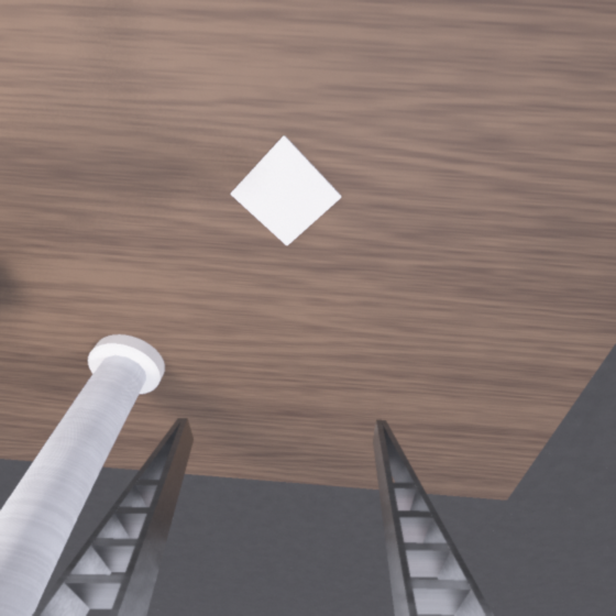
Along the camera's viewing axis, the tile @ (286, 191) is 14 inches out.
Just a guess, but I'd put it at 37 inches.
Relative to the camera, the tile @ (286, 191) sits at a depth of 14 inches.
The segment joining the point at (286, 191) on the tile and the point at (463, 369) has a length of 12.1 inches.
